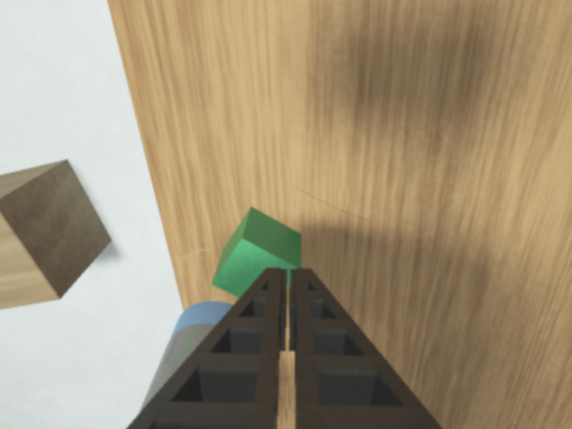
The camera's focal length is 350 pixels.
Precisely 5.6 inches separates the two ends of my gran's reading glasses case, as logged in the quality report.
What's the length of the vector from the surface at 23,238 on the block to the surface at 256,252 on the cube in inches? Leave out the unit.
3.1
